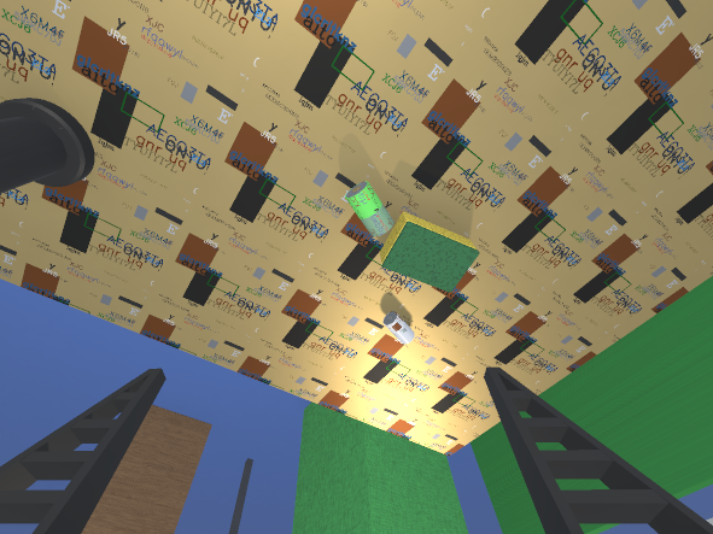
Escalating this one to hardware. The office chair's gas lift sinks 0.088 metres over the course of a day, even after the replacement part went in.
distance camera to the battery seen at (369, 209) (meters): 0.379
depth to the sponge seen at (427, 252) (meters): 0.408
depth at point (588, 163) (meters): 0.398
